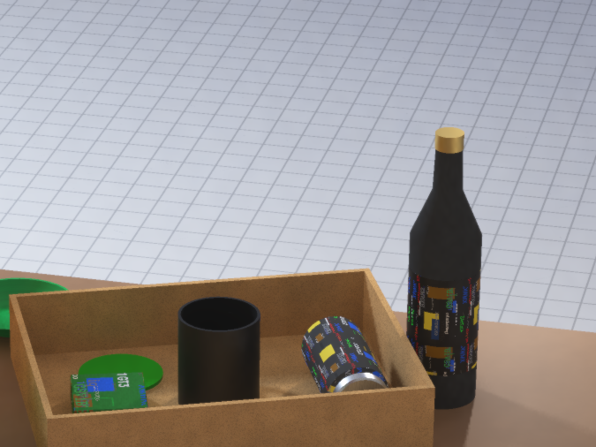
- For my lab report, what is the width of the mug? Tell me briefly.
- Close to 9 centimeters.
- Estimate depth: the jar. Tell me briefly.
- Estimated at 339 centimeters.
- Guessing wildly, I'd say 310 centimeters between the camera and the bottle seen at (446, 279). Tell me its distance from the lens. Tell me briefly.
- Roughly 337 centimeters.
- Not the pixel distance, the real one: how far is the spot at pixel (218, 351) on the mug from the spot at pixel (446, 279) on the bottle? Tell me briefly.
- Roughly 25 centimeters in a straight line.
